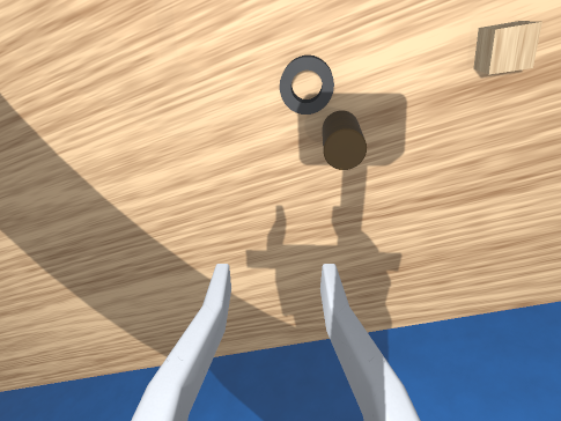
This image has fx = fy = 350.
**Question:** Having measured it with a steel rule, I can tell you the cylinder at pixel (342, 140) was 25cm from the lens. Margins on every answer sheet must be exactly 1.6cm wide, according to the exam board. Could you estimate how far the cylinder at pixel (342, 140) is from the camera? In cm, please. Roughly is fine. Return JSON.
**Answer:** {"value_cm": 25}

